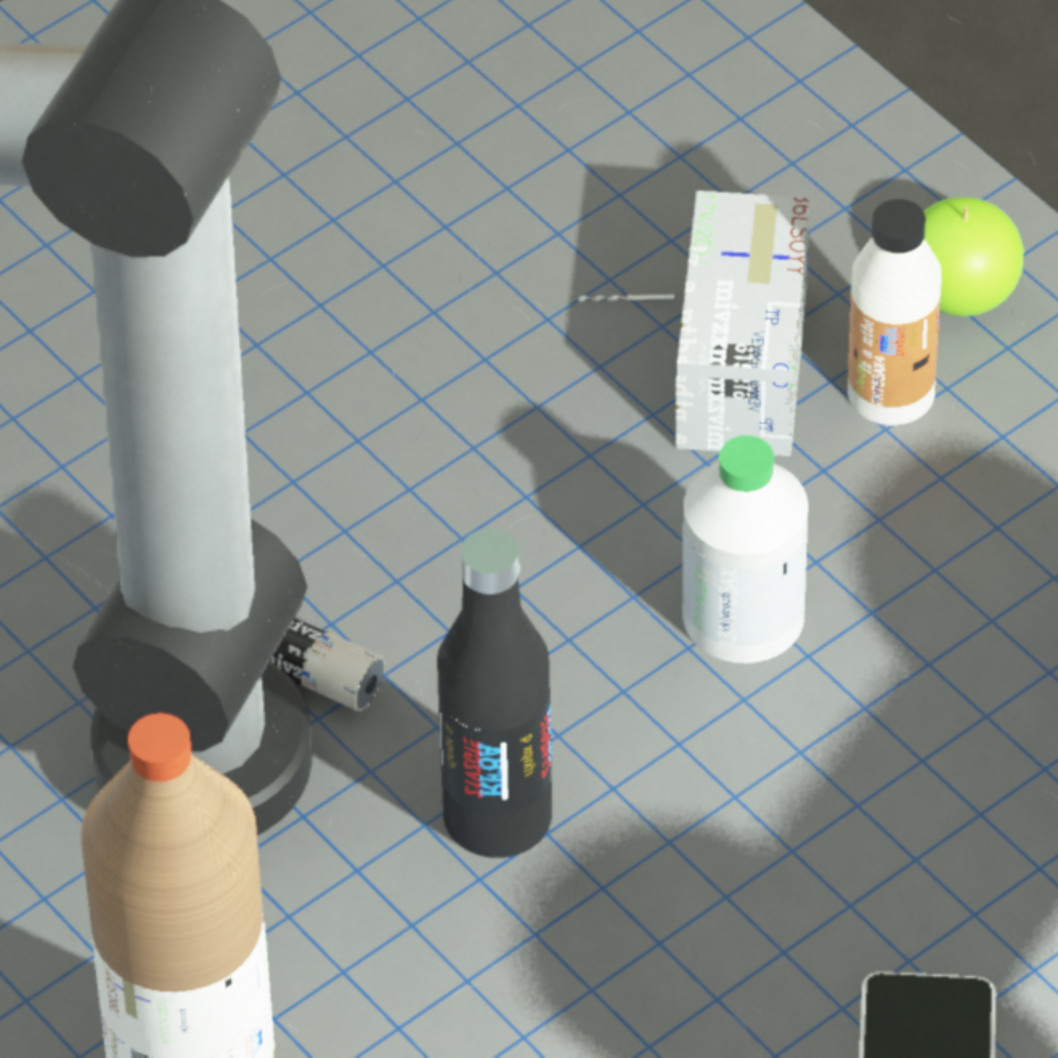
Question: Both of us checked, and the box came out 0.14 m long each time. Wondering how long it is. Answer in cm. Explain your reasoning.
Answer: True size = 14.0 cm (as stated)
Answer: 14.0 cm
